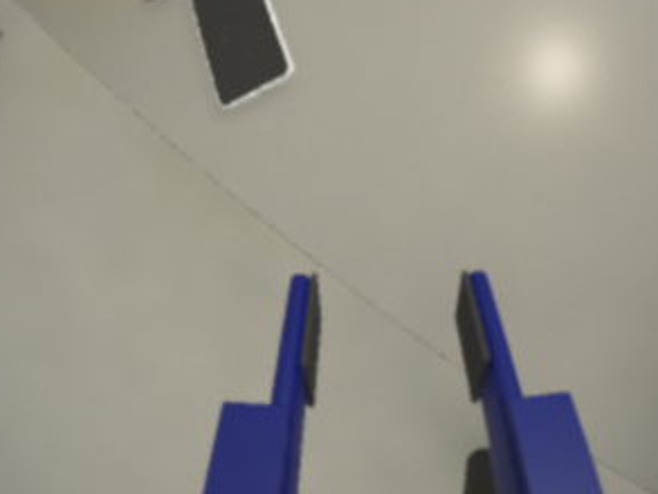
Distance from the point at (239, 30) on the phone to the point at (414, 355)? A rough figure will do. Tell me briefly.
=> About 0.9 m.
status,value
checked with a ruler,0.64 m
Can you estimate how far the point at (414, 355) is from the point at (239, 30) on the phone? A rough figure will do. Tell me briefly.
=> That's given as 0.64 m.
